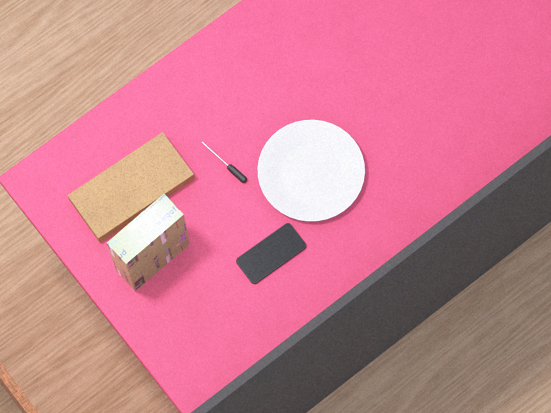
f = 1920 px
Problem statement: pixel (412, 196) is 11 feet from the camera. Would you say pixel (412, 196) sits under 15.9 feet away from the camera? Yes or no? yes
